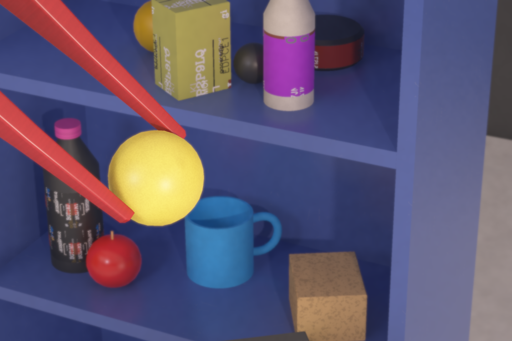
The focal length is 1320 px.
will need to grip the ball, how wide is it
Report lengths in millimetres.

39 millimetres.

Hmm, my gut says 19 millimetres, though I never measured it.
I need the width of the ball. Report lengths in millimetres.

39 millimetres.

